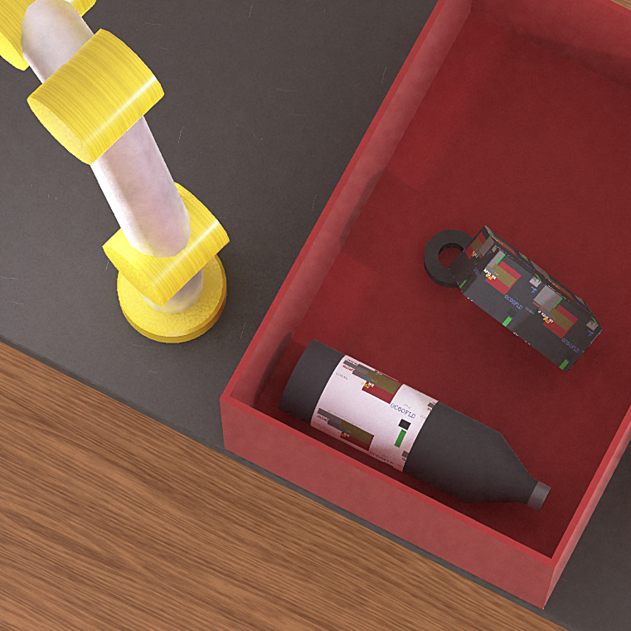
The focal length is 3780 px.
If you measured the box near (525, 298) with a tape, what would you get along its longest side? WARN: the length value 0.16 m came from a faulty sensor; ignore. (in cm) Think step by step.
Distance from the camera ≈ 419.5 cm
Endpoints: (463, 251), (588, 347)
Apparent span = √((588 - 463)² + (347 - 251)²) = 158 px
Physical span = distance from the camera × apparent span / focal length = 419.5 × 158 / 3780 = 17.5 cm
